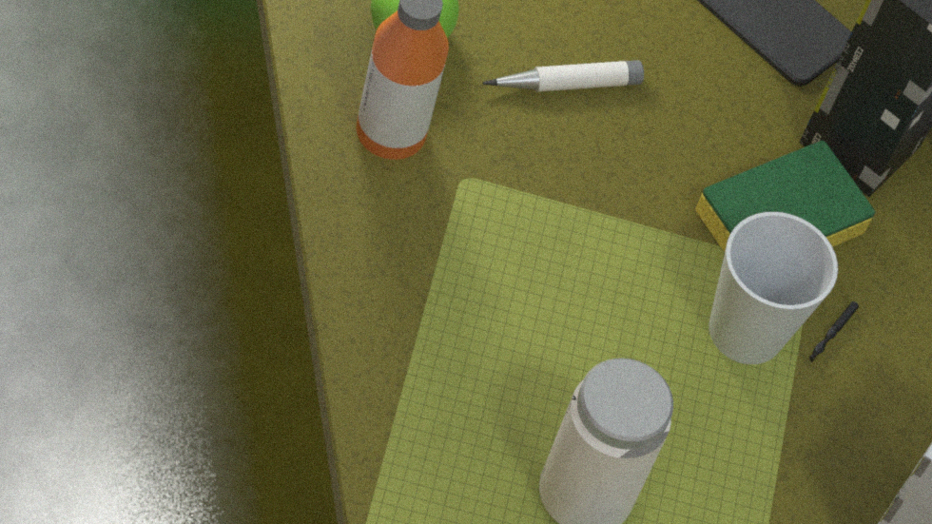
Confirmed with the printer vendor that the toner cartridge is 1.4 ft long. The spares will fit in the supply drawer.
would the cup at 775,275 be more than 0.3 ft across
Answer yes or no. yes
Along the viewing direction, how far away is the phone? ~6.4 ft
